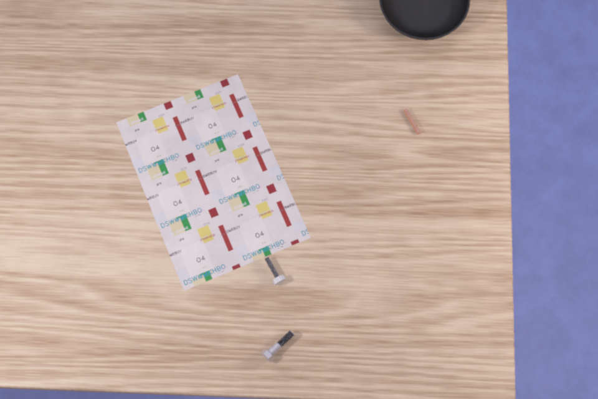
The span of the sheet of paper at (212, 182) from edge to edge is 0.2 m.
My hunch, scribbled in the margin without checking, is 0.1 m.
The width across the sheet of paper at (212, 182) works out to 0.2 m.
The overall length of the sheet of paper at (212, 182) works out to 0.3 m.
